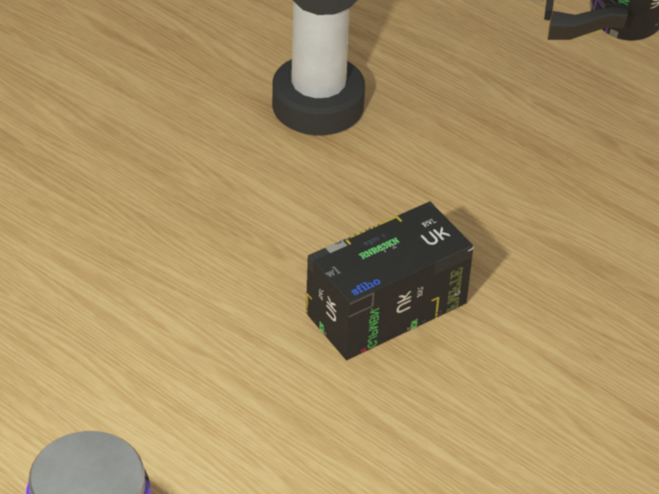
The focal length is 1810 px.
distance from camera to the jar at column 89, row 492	1.27 m
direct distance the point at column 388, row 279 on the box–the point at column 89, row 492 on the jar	0.35 m
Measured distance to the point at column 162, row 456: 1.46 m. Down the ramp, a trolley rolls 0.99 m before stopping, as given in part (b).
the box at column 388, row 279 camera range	1.5 m
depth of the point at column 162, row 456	1.46 m
